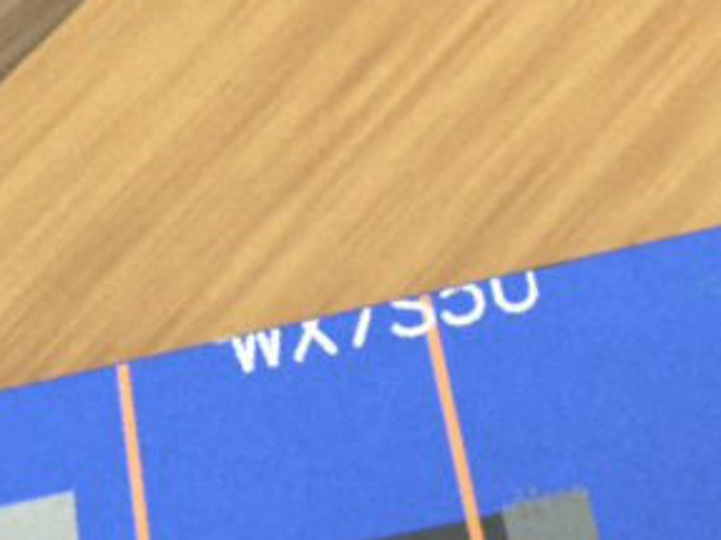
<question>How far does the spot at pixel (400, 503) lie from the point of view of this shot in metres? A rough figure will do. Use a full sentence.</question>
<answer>Seen from the camera, the spot at pixel (400, 503) lies at a depth of 0.18 metres.</answer>
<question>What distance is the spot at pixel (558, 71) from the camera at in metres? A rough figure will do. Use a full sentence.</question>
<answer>The range from the camera to the spot at pixel (558, 71) is 0.24 metres.</answer>
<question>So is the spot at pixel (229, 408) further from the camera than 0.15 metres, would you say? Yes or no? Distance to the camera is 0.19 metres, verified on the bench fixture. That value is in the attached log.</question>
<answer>Yes.</answer>
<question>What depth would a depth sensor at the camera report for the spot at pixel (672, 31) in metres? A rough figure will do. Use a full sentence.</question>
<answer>In camera coordinates, the spot at pixel (672, 31) has a depth of 0.23 metres.</answer>
